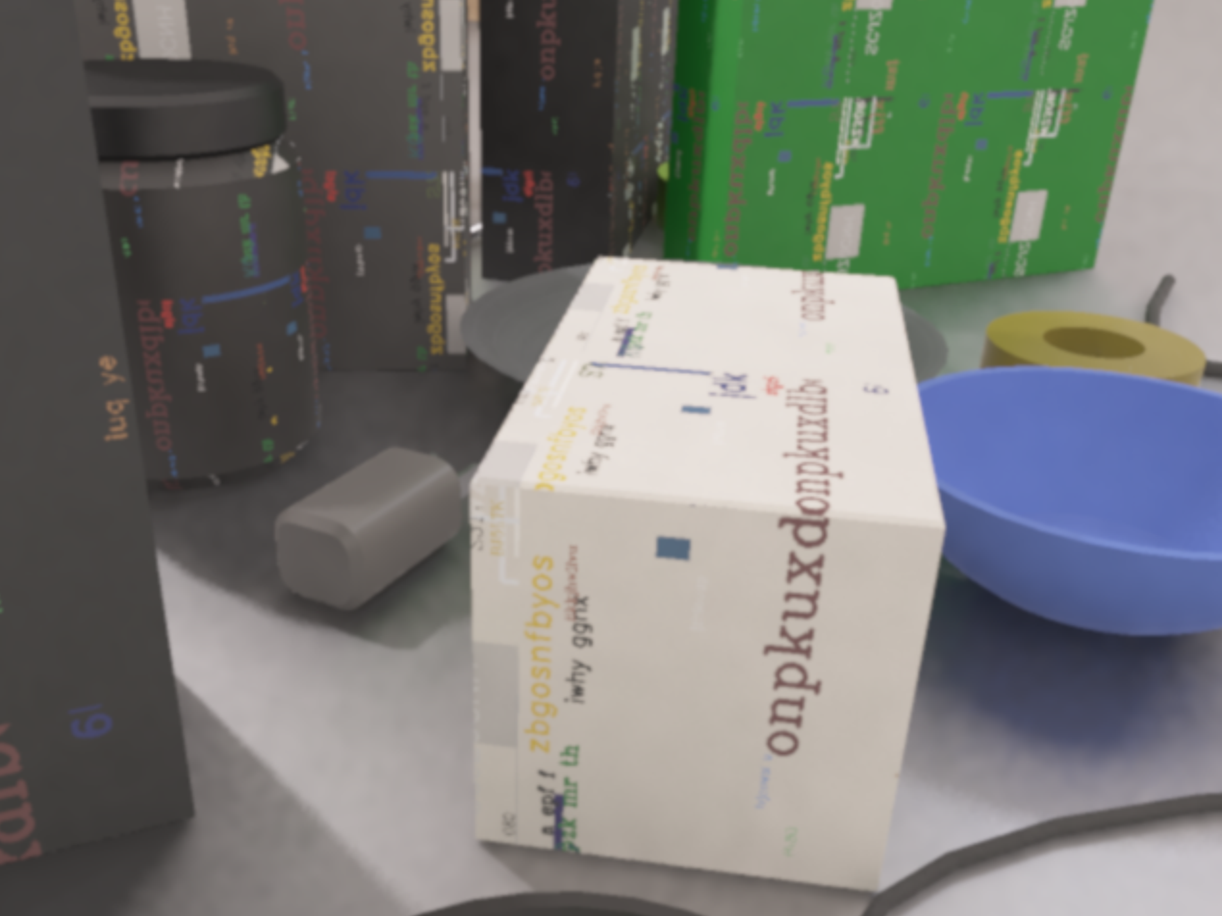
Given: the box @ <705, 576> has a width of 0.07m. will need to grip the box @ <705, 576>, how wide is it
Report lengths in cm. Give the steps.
Physical span ≈ 7.0 cm (given)
Answer: 7.0 cm
